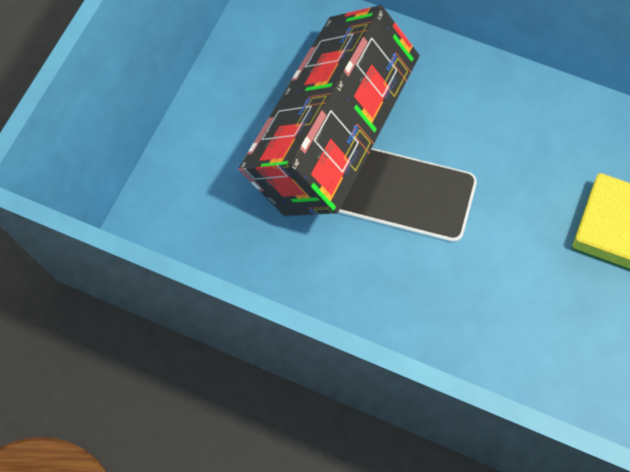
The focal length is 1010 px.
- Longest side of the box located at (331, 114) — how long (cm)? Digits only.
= 20.8
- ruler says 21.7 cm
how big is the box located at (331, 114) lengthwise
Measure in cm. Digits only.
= 21.7
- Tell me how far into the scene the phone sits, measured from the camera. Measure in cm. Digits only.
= 99.3
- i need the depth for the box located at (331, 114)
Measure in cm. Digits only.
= 91.4
